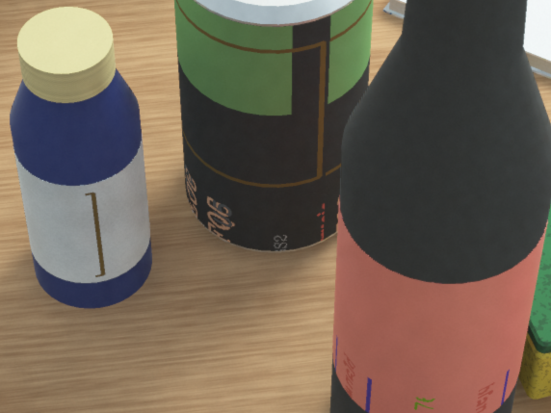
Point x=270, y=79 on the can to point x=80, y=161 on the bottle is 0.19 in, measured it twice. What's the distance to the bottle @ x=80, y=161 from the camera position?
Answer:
Around 22.1 in.
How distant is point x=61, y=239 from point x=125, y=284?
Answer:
I'd say 1.4 in.
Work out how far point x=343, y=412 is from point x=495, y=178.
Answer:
About 5.1 in apart.
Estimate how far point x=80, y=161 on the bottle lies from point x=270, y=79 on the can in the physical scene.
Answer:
It looks closer to 2.6 in, so I'd double-check that 0.19 in.
